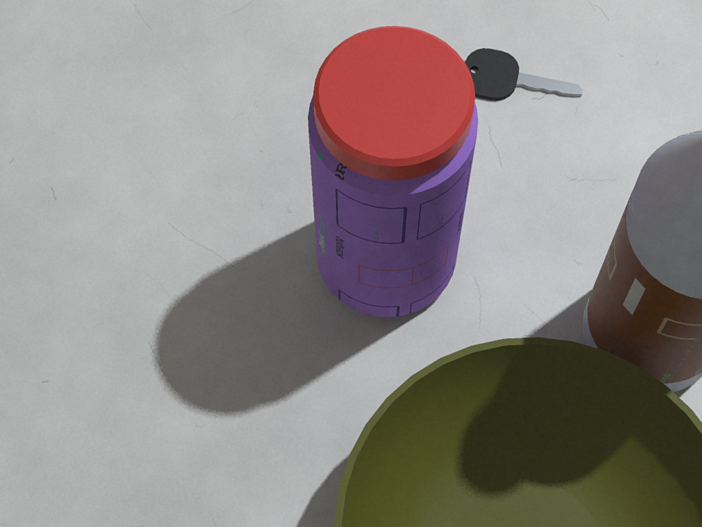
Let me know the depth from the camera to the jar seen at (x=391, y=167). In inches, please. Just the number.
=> 19.3
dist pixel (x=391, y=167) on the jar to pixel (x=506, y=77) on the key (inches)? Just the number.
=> 7.7
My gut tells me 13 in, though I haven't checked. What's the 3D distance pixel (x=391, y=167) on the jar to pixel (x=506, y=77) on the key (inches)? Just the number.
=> 7.7
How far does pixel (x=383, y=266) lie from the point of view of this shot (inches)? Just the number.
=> 22.2
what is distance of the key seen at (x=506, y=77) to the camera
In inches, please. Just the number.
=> 26.3
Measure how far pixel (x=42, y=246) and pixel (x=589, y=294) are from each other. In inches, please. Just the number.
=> 9.8
